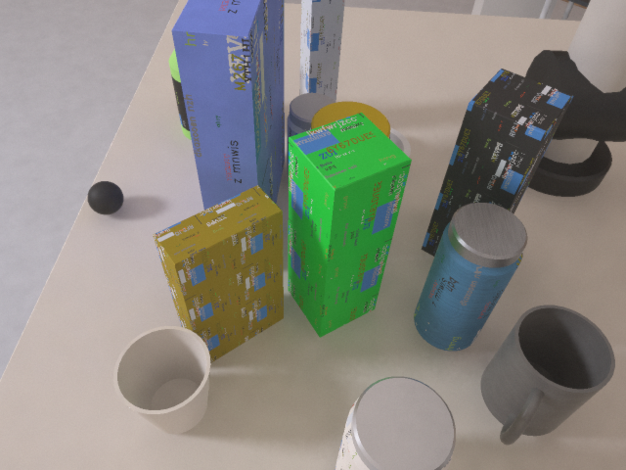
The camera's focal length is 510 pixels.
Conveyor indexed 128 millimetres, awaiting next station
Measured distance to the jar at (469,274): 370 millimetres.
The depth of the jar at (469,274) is 370 millimetres.
